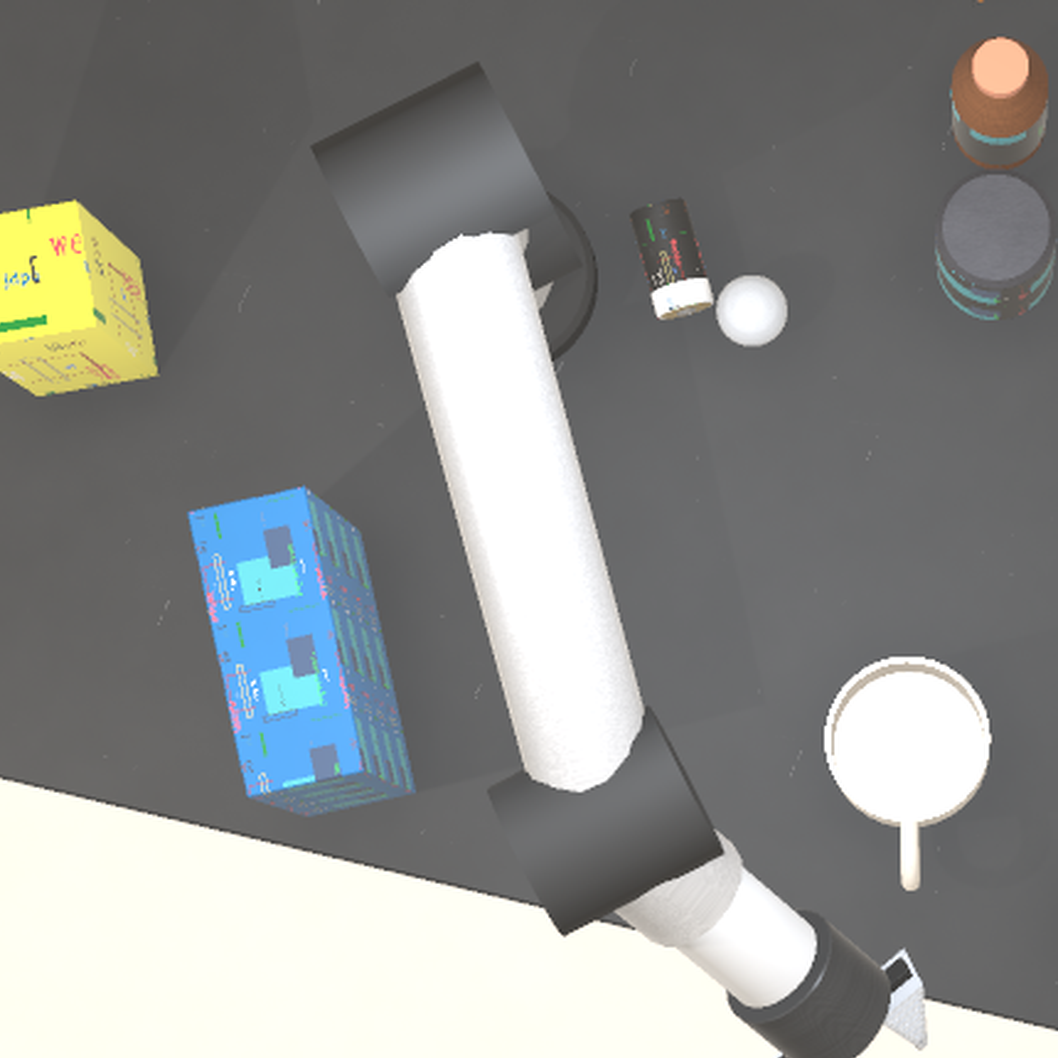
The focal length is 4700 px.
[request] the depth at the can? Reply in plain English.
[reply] About 2.54m from the camera.
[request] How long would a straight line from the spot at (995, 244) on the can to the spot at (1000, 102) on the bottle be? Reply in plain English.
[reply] Around 0.08m, point to point.
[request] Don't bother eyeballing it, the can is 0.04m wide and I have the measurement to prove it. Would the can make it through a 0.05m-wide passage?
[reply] yes
